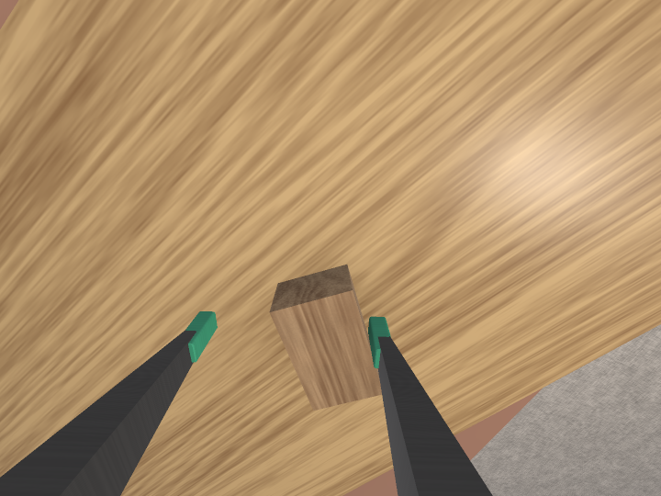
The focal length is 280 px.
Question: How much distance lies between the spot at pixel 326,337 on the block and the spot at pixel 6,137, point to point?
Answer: approx. 17 cm

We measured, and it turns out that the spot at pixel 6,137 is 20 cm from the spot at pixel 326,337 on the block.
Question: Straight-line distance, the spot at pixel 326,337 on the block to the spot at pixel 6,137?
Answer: 20 cm

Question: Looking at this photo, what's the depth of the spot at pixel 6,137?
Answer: approx. 14.6 cm

